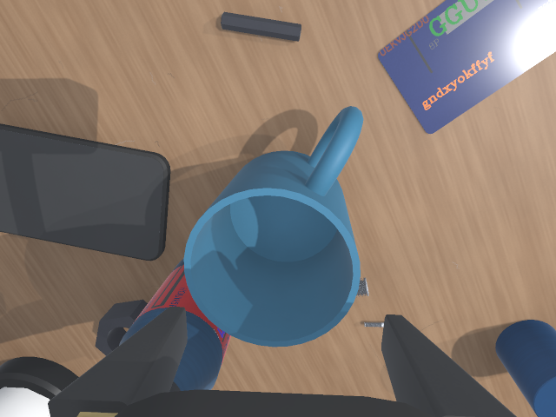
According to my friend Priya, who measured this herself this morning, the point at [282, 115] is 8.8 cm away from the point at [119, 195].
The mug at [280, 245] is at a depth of 18.6 cm.
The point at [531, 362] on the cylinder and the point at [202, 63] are 19.9 cm apart.
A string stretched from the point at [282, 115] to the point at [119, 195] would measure 8.8 cm.
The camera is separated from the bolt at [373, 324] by 19.6 cm.
